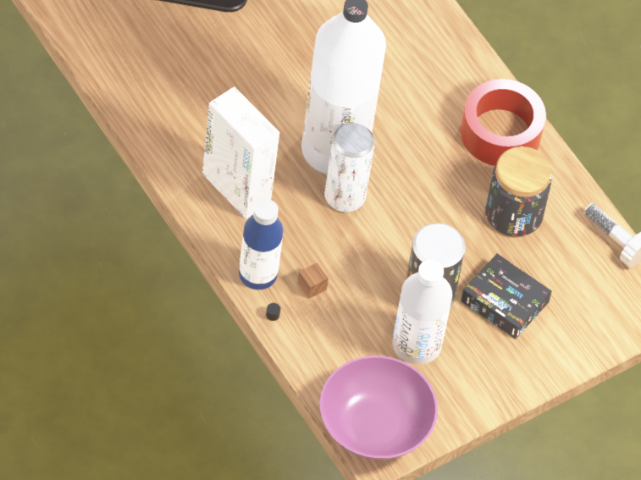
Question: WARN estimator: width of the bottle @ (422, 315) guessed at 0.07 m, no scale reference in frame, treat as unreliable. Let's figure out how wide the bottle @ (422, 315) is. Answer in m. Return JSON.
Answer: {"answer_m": 0.06}

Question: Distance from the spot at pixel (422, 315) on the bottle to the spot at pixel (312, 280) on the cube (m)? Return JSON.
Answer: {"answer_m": 0.19}

